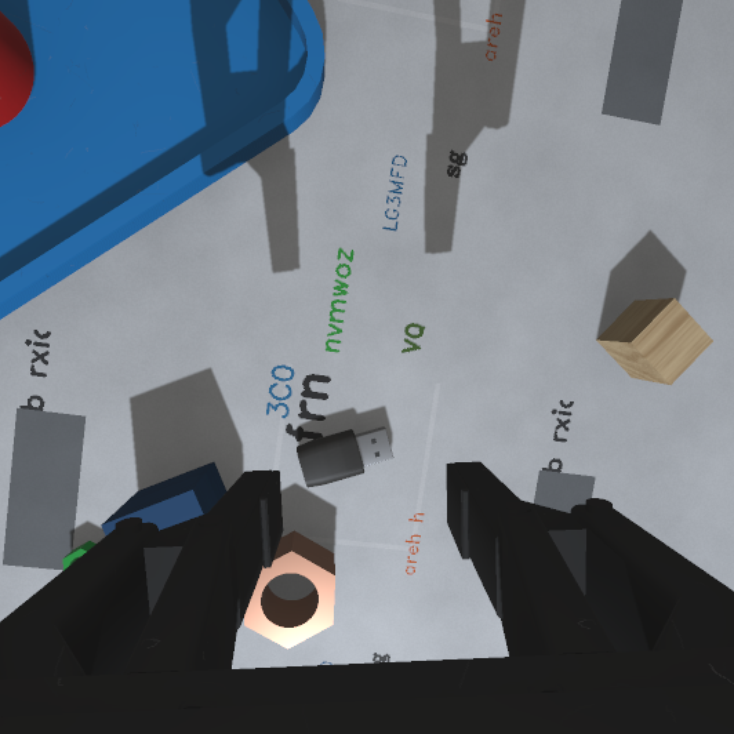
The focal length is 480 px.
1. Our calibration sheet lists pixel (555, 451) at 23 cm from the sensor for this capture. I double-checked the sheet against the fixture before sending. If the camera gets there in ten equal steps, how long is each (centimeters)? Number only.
2.3
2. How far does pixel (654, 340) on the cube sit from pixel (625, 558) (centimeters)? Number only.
14.2
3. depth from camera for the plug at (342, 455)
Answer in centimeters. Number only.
21
